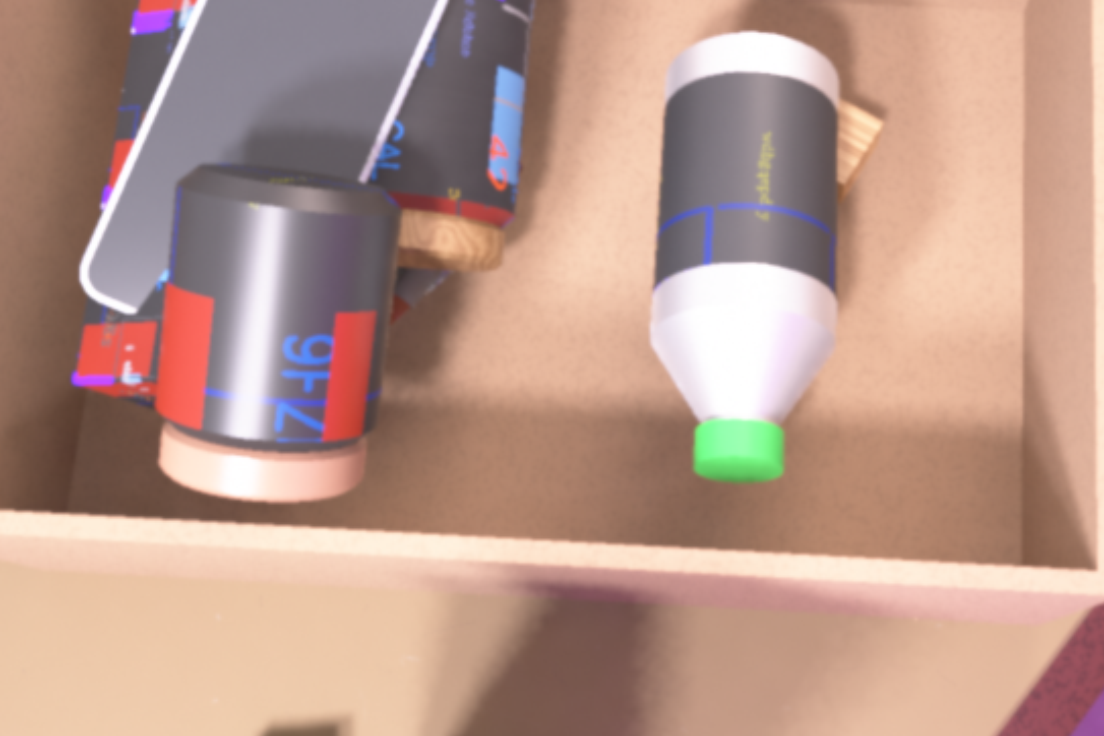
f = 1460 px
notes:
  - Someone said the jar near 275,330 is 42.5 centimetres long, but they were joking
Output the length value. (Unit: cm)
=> around 9.8 centimetres
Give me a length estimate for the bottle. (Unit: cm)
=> around 15.7 centimetres
